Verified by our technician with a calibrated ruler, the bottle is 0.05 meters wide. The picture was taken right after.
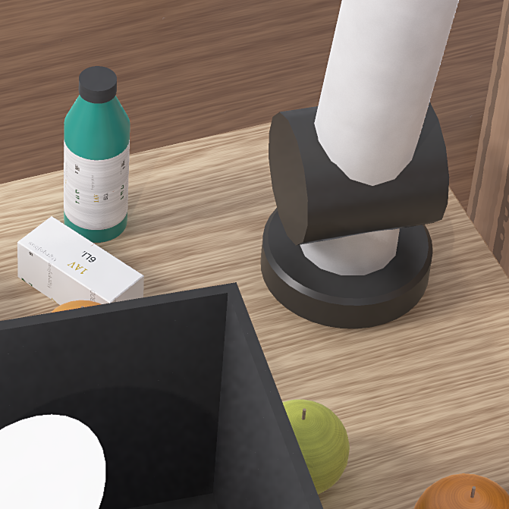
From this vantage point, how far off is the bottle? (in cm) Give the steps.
Physical span ~ 5.0 cm (from the question)
Endpoints: (64, 153), (129, 155)
Apparent span = sqrt((129 - 64)**2 + (155 - 153)**2) = 65 px
Focal length ~ 2350 px
Depth = focal length * physical span / apparent span = 2350 * 5.0 / 65 = 180.8 cm
